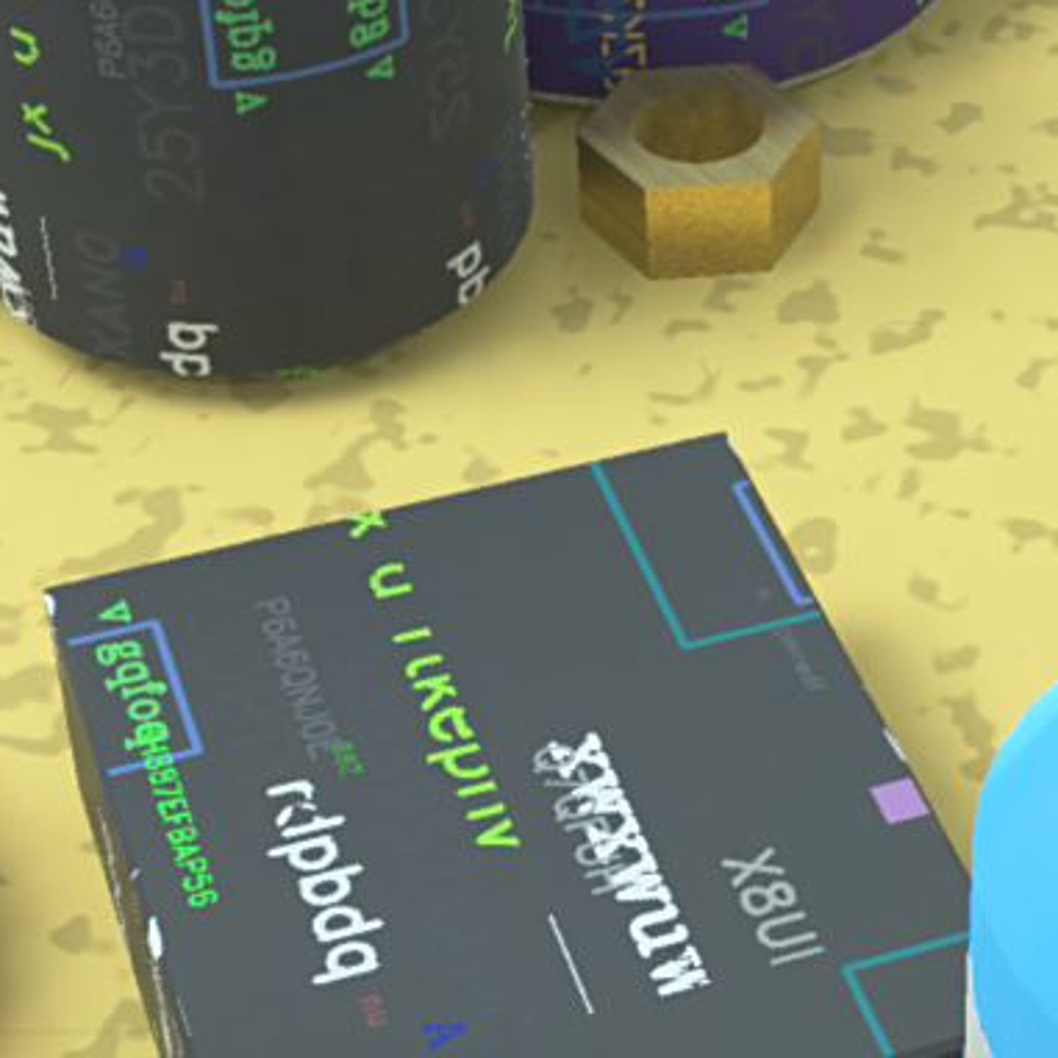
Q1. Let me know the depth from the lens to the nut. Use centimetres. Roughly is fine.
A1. In camera coordinates, the nut has a depth of 45 cm.

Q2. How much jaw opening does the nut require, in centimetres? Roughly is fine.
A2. Measured across, the nut comes to 3 cm.

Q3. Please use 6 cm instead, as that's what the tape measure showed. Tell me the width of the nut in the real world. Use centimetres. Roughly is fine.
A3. The nut measures 6 cm across.

